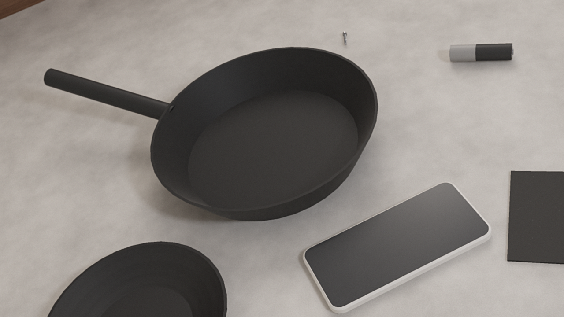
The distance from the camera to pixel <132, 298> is 66 cm.
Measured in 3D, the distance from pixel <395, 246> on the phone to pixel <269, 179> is 16.1 cm.
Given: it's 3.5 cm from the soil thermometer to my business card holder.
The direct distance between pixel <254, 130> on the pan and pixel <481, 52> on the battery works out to 25.9 cm.
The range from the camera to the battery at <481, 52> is 76.4 cm.
